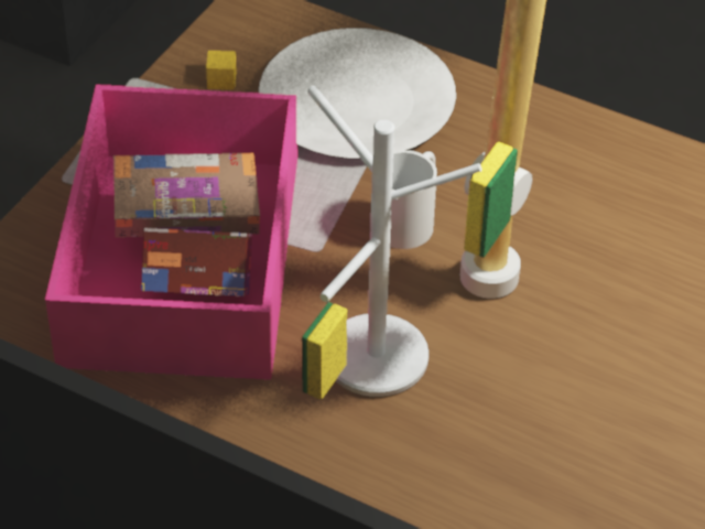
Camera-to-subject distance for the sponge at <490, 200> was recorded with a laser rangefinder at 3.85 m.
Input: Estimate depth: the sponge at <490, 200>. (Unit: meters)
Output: 3.85 m
